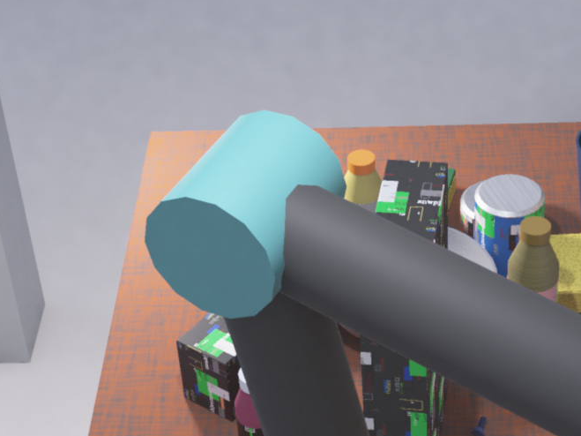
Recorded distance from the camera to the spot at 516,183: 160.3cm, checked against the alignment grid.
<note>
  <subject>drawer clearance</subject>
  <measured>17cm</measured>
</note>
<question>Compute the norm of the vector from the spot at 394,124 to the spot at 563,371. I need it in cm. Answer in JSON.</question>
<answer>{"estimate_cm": 231.1}</answer>
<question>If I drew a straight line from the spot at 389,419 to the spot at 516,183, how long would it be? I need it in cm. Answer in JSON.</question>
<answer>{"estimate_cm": 40.4}</answer>
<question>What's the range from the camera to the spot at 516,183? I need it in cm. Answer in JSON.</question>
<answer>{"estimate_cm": 160.3}</answer>
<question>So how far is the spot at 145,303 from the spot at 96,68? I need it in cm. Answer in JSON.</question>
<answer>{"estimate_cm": 183.5}</answer>
